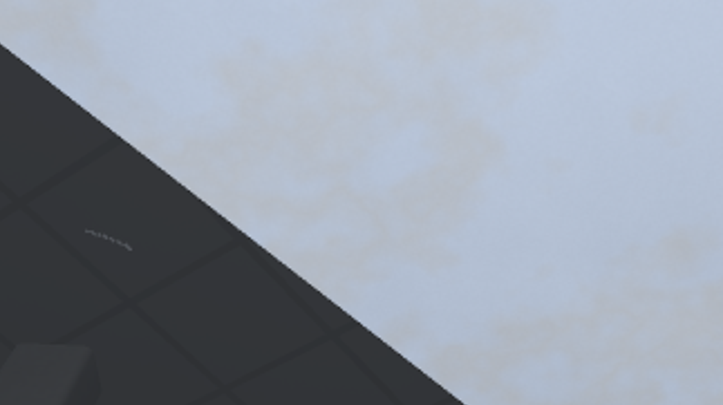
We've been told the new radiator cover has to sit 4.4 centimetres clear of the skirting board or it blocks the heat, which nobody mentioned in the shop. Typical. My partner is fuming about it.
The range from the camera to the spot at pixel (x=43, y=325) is 19.7 centimetres.
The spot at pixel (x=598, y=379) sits 19.3 centimetres from the camera.
